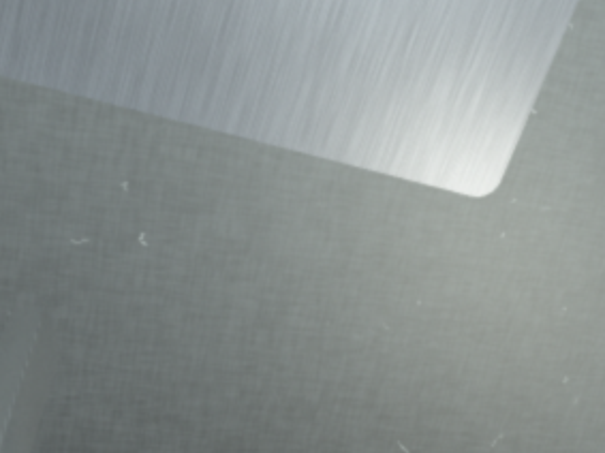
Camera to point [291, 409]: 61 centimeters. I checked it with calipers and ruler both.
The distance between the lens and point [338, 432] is 63 centimeters.
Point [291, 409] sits 61 centimeters from the camera.
